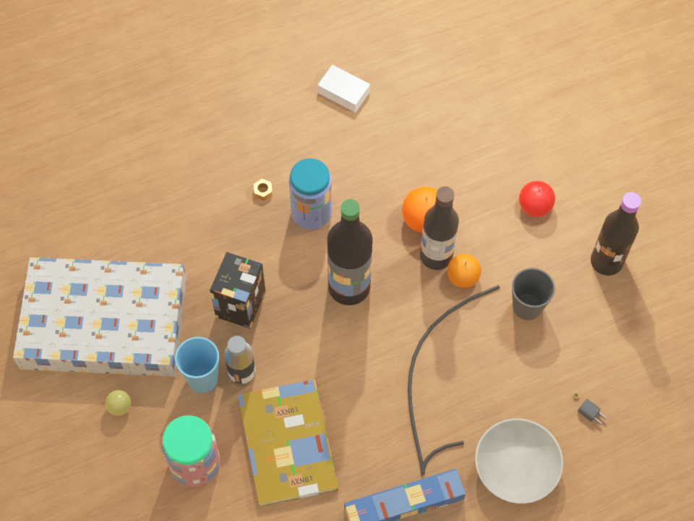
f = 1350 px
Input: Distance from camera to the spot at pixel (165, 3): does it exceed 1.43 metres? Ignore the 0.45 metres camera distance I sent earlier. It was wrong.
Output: Yes.
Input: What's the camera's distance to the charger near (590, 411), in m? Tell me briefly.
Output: The charger near (590, 411) is at a depth of 2.29 metres.
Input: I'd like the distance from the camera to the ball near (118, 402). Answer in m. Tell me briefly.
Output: Seen from the camera, the ball near (118, 402) lies at a depth of 2.27 metres.
